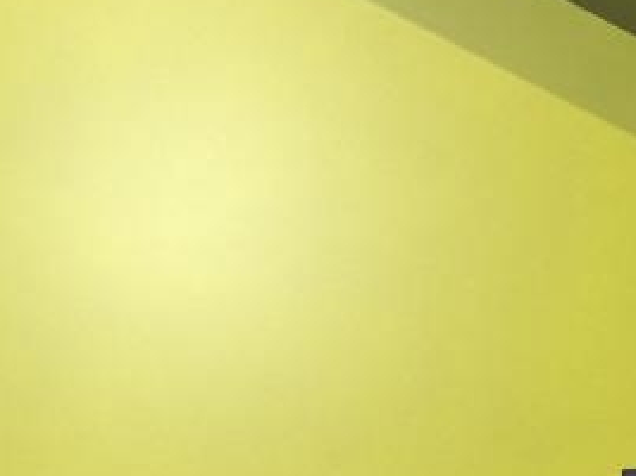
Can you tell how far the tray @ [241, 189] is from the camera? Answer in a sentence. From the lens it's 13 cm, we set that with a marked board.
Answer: The camera is 13 cm from the tray @ [241, 189].
